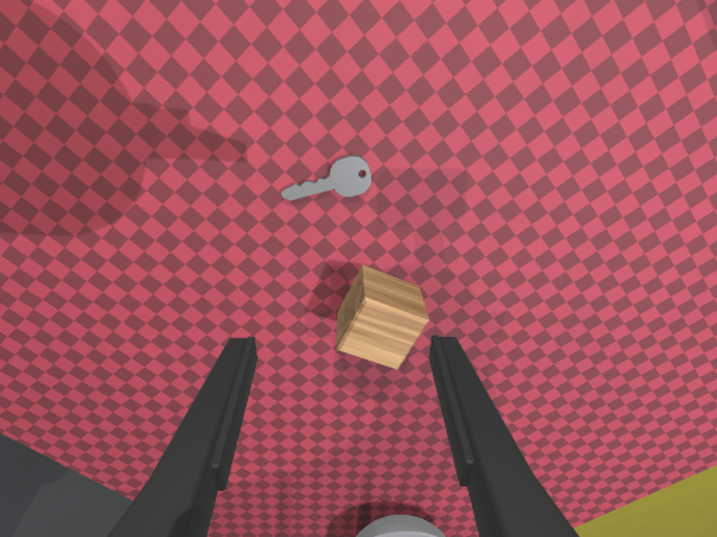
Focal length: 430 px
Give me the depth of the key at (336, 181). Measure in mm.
Its depth is about 207 mm.

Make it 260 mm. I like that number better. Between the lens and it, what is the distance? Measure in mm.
The camera is 207 mm from the key at (336, 181).

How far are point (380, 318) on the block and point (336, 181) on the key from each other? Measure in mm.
Roughly 70 mm in a straight line.

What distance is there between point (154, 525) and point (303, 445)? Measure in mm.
It's about 258 mm.

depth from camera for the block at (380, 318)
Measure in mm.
It's roughly 208 mm from the lens.

